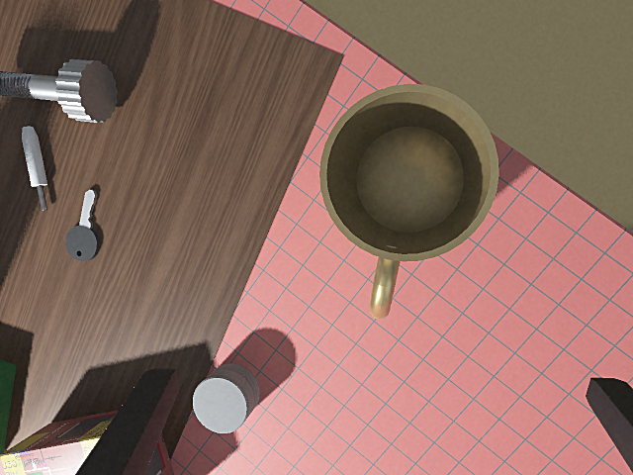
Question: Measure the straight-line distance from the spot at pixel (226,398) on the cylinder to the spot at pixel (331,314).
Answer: 8.6 cm

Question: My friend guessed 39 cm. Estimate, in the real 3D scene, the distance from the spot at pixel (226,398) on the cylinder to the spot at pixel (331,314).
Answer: 8.6 cm

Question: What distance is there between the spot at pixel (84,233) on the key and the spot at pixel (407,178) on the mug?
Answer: 22.7 cm

